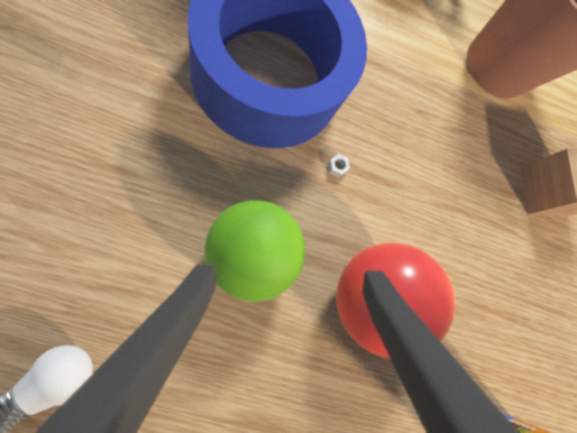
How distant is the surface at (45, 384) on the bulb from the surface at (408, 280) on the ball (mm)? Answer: 182 mm
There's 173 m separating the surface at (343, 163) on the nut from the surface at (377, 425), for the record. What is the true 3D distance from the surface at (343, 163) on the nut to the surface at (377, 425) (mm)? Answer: Roughly 173 mm. The 173 m figure must have the wrong number or unit.
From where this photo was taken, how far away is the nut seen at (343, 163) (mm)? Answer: 258 mm
